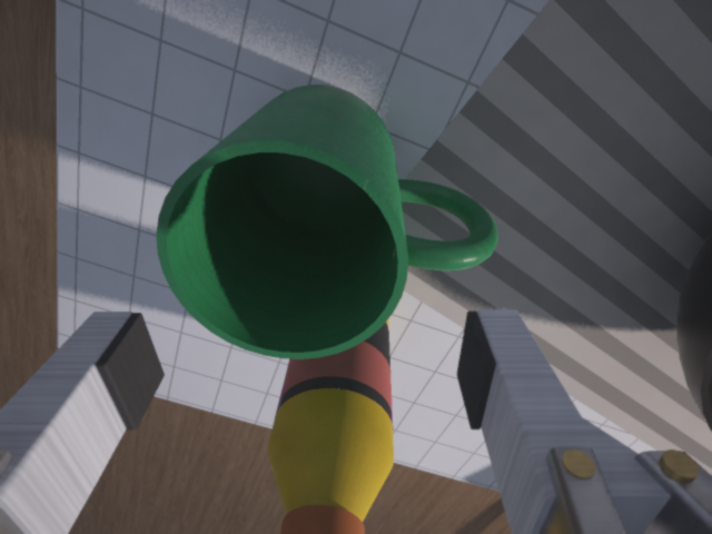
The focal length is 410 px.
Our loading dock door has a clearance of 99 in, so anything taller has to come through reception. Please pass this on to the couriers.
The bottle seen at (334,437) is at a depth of 6 in.
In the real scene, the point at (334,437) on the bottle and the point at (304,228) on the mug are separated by 4 in, point to point.
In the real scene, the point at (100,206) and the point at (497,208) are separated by 8 in, point to point.
